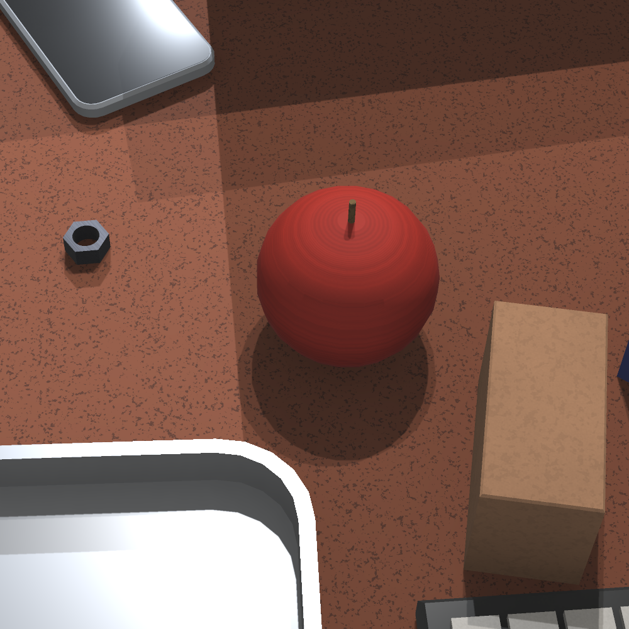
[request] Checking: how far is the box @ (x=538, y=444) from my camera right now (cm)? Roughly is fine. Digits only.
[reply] 48
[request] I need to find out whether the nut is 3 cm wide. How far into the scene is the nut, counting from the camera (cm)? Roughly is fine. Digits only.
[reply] 60
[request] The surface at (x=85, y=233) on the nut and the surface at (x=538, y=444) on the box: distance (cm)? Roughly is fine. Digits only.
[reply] 22
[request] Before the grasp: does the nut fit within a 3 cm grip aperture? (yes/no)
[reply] Yes.
